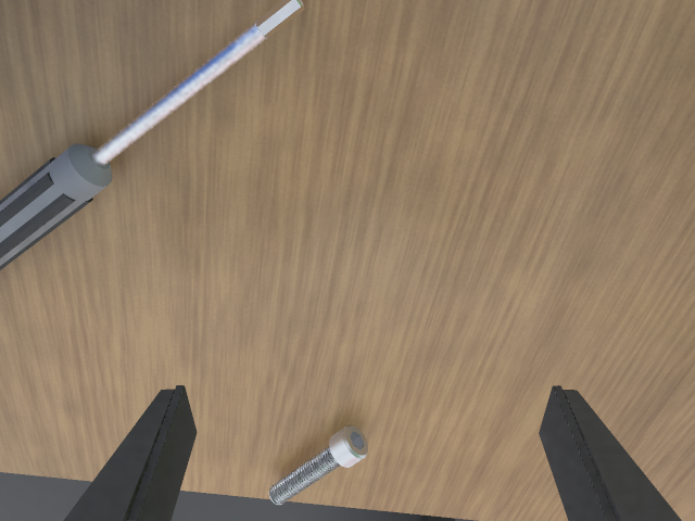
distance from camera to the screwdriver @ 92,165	13 centimetres
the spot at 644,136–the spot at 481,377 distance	9 centimetres
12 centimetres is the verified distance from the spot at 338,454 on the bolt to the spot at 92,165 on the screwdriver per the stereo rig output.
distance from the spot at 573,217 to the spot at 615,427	9 centimetres
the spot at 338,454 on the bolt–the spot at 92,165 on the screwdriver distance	12 centimetres
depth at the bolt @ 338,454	18 centimetres
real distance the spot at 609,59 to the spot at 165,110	10 centimetres
